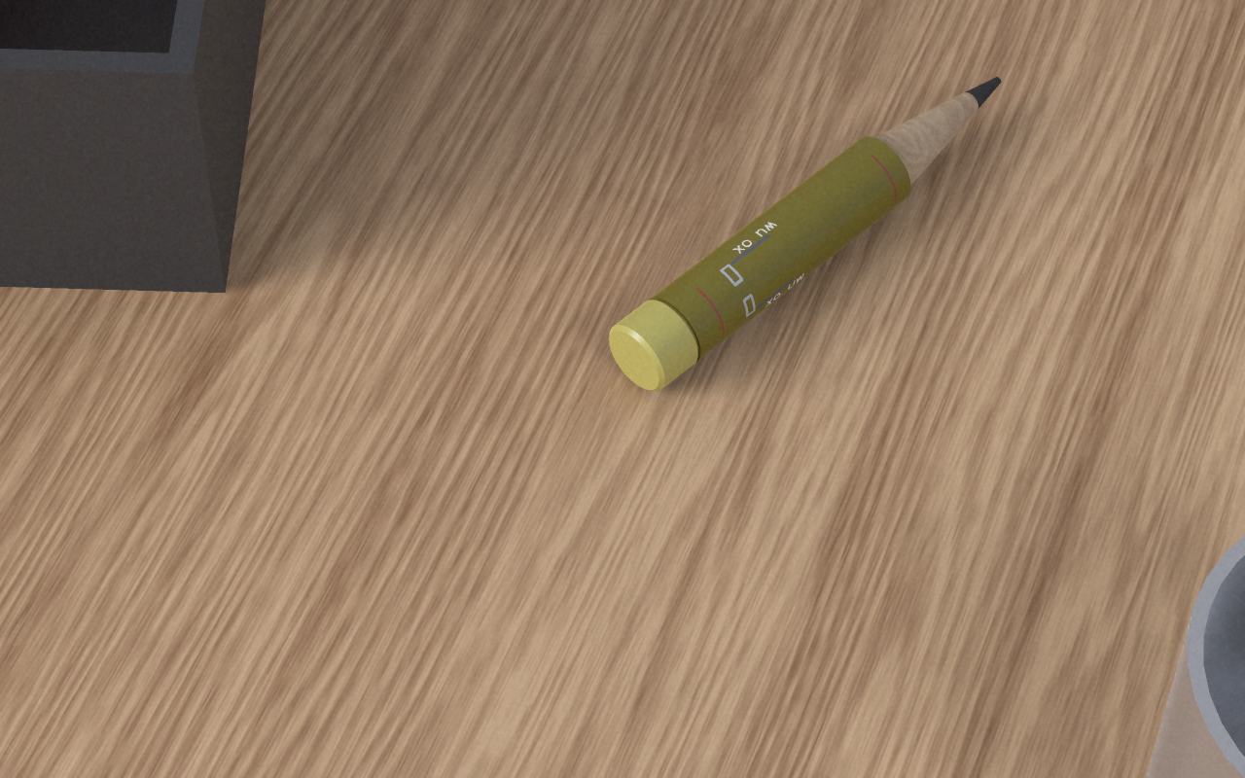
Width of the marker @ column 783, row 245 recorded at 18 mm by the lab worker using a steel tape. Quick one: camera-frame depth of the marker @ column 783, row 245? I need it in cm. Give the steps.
True size ~ 1.8 cm (given)
Opposite edges: (787, 193), (833, 254)
Size in pixels = sqrt((833 - 787)**2 + (254 - 193)**2) = 76 px
Focal length ~ 3120 px
Depth = focal length * true size / size in pixels = 3120 * 1.8 / 76 = 73.9 cm
